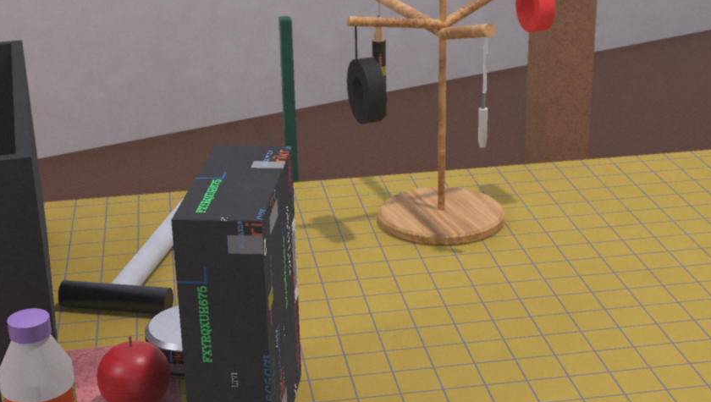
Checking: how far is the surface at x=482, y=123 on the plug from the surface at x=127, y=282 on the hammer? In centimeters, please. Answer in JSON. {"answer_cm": 39.2}
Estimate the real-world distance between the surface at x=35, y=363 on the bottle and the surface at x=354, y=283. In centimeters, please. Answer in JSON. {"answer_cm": 42.6}
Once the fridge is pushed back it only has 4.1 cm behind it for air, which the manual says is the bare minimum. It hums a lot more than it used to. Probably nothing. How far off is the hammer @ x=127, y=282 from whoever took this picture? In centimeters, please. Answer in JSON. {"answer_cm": 118.1}
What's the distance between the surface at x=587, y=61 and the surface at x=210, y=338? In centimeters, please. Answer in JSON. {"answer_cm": 266.2}
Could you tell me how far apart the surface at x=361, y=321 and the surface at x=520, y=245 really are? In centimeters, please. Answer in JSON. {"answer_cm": 23.9}
